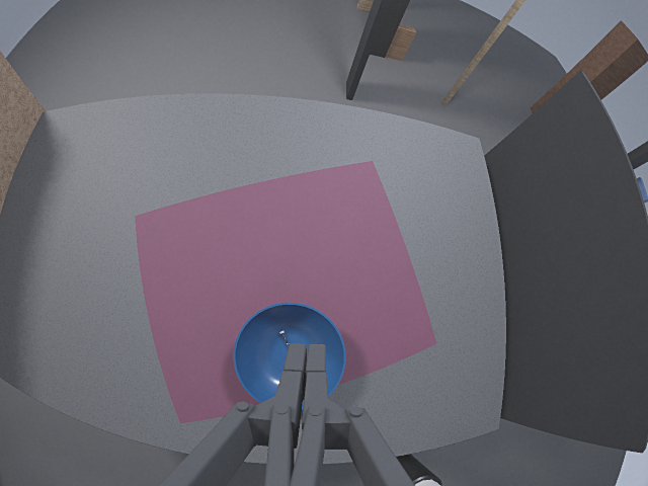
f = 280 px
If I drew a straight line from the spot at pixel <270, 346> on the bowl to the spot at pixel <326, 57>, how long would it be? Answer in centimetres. 200.6
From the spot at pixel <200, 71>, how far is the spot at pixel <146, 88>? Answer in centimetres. 40.4
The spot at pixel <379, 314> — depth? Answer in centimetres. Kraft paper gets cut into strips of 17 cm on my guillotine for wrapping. 43.1
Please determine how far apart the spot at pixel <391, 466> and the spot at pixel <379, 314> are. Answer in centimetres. 37.7
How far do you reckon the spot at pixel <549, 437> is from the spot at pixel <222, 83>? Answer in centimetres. 345.5
